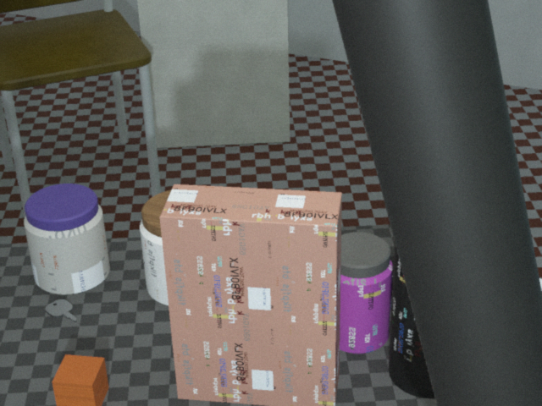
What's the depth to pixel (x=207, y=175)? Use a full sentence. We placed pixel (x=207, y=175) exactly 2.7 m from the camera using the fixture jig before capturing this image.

The distance from the camera to pixel (x=207, y=175) is 2.7 m.

